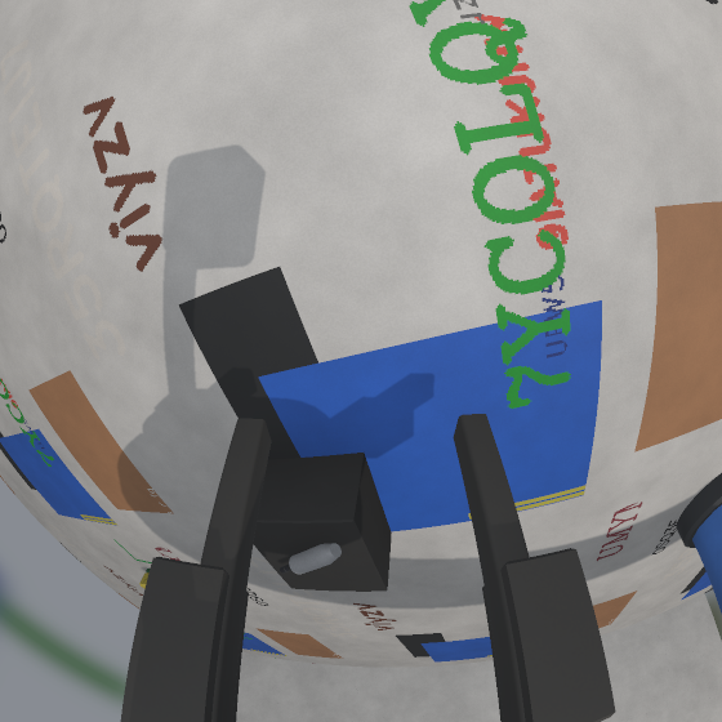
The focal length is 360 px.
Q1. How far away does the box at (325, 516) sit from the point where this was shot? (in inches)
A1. 5.5 inches

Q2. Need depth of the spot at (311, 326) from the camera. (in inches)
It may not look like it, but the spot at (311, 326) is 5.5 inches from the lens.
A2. 5.5 inches

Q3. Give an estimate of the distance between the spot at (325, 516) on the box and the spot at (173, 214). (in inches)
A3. 5.5 inches

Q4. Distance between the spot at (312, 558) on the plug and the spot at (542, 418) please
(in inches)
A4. 4.8 inches

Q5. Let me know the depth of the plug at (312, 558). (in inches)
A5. 5.5 inches

